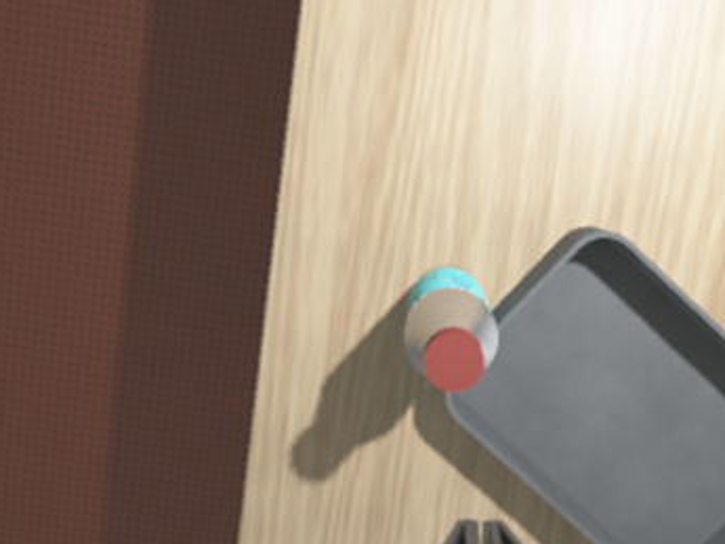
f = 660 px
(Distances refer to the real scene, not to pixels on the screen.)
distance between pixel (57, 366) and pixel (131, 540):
404 millimetres
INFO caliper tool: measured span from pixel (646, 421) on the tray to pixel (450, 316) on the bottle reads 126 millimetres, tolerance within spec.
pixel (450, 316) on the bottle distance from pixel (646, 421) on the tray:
126 millimetres
